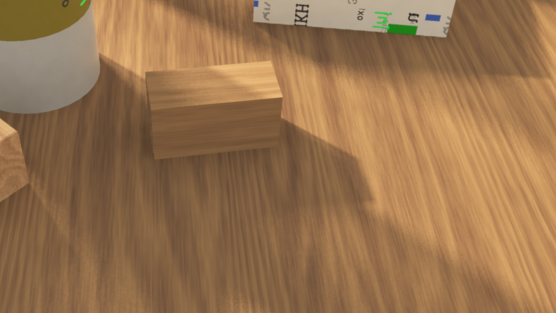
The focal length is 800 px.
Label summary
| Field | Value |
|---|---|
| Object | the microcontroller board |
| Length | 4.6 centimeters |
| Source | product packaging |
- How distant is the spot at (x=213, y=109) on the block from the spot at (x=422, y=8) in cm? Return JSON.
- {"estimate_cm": 14}
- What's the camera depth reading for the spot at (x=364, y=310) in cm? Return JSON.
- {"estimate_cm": 29}
